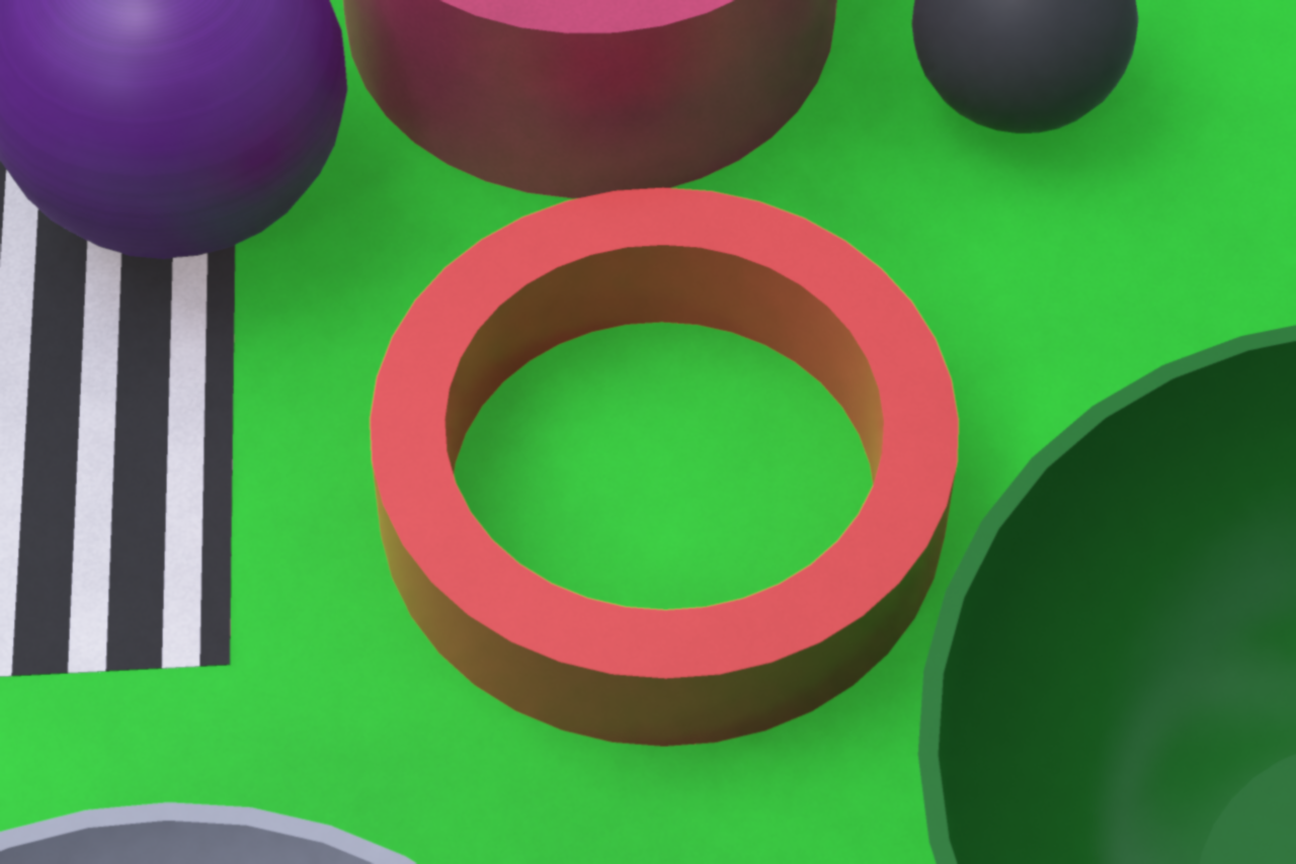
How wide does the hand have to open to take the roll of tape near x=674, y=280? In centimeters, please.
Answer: 10 centimeters.
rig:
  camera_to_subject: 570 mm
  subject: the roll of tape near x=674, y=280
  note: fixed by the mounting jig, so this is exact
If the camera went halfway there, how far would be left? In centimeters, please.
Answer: 28.5 centimeters.
